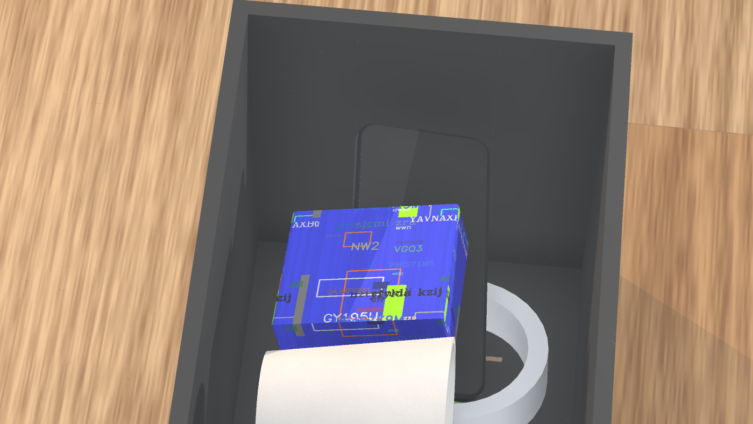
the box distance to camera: 1.31 m
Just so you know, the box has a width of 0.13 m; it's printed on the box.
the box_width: 0.13 m
